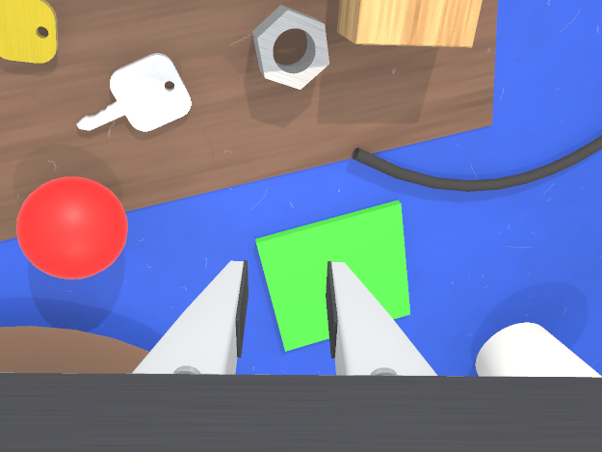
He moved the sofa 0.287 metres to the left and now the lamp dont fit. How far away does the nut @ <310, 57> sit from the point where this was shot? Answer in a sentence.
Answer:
It's 0.204 metres away.
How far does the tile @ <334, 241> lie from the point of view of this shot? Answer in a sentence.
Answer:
The camera is 0.258 metres from the tile @ <334, 241>.
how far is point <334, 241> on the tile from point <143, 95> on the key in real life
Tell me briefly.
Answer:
Approximately 0.11 metres.
